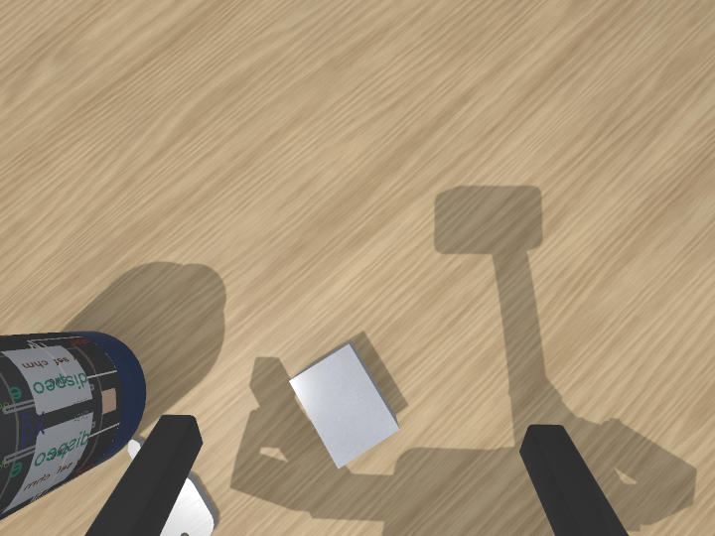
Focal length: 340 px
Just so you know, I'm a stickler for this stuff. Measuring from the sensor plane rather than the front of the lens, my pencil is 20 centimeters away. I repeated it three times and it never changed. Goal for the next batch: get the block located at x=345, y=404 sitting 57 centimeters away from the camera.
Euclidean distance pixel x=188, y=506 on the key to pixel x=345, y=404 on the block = 8 centimeters.
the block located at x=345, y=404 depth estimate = 13 centimeters.
